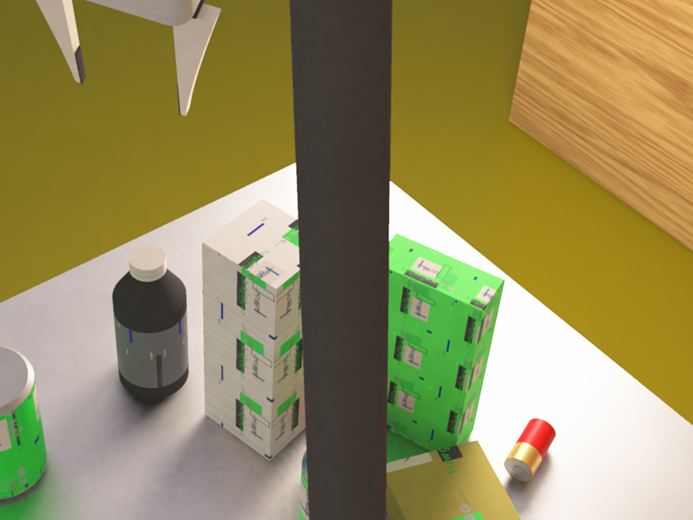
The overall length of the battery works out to 6 centimetres.
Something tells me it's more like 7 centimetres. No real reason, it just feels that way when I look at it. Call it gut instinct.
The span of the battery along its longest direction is 6 centimetres.
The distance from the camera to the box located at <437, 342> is 99 centimetres.
